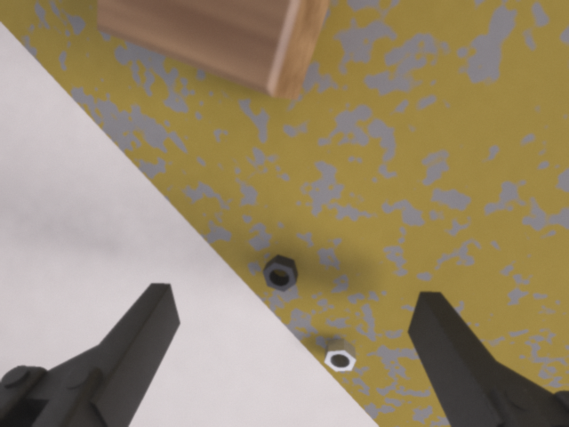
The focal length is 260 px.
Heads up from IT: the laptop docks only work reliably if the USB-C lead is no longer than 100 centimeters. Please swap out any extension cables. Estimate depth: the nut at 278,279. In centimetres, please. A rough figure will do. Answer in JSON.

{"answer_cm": 11}

